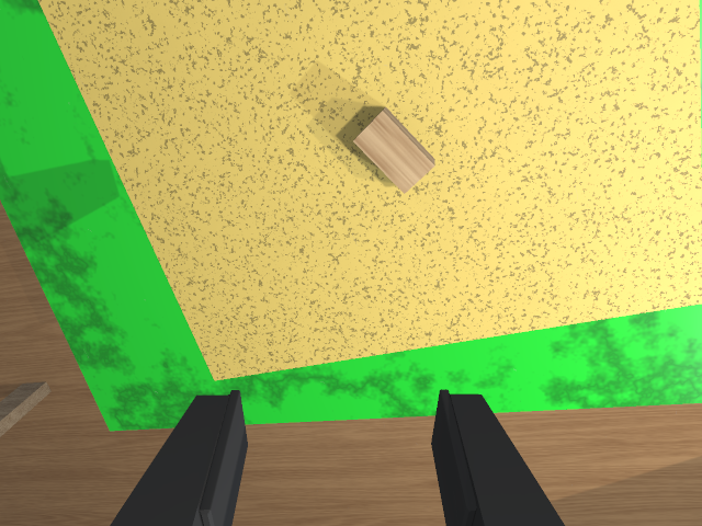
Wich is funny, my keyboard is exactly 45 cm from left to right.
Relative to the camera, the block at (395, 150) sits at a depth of 32 cm.
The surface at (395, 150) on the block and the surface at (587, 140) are 13 cm apart.
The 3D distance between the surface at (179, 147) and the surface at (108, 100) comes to 6 cm.
